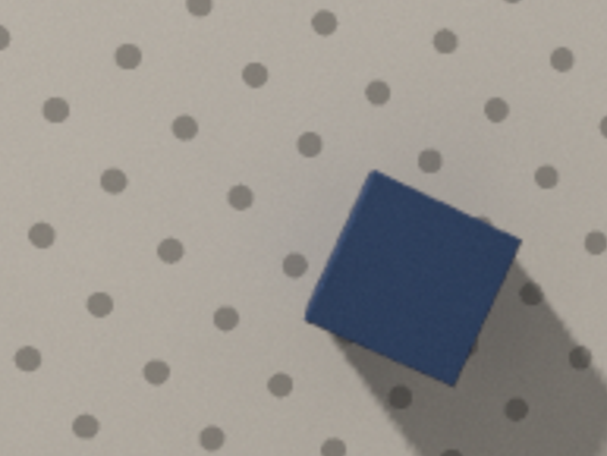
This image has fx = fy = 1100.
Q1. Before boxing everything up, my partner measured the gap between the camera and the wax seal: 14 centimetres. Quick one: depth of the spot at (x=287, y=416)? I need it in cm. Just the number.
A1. 25.1

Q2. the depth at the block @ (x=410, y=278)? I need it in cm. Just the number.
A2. 21.6

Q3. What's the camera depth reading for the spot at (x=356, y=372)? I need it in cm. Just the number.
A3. 25

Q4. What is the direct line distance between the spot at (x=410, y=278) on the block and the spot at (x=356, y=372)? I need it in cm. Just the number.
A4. 4.2

